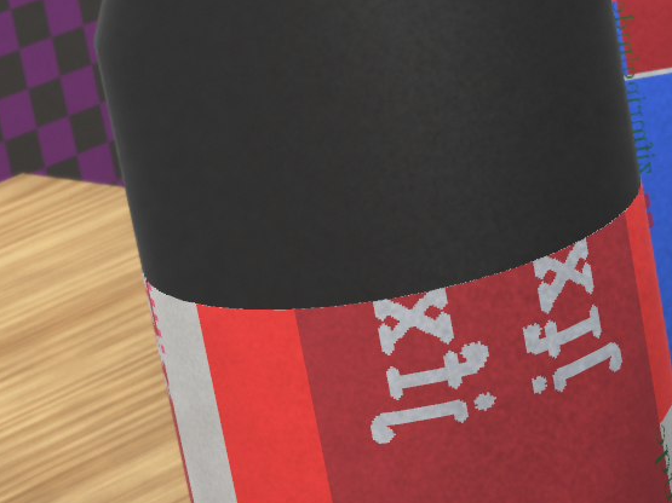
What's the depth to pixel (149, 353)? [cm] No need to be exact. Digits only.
90
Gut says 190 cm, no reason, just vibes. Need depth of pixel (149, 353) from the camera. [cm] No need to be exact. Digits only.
90
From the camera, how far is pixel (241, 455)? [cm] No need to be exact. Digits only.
45
